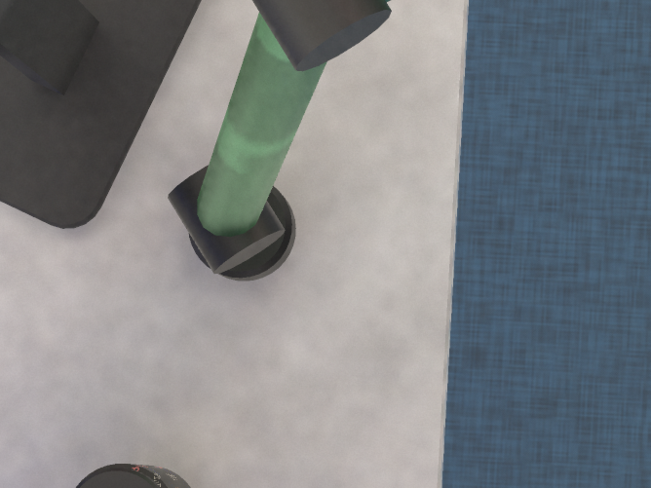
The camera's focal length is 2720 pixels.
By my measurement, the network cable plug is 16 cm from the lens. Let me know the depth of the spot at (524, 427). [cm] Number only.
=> 252
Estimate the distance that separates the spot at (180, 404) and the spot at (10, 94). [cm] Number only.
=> 24
